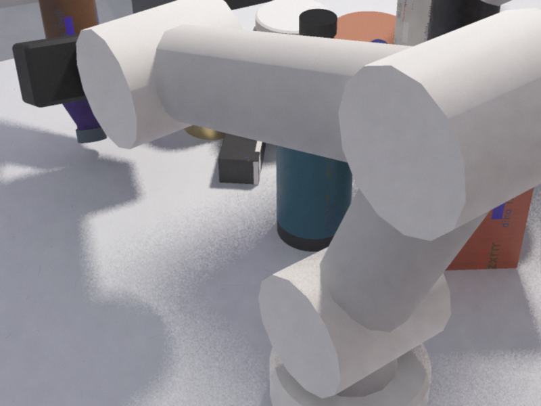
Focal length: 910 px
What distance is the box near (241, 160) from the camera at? 0.876 m
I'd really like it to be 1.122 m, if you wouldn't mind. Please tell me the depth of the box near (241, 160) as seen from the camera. 0.876 m
